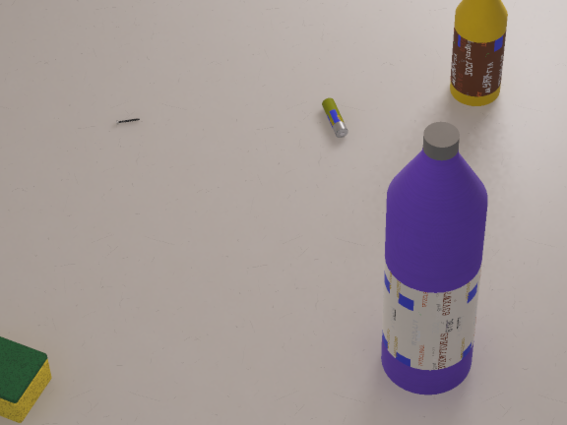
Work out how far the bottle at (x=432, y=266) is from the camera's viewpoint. 1.47 m.
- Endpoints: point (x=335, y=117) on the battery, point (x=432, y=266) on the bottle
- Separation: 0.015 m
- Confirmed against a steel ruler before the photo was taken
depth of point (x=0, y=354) 1.61 m.
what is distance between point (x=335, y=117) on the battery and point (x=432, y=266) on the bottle I think there's been a mix-up: it looks like 0.41 m, not 0.015 m.
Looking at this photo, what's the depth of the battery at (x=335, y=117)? 1.85 m.
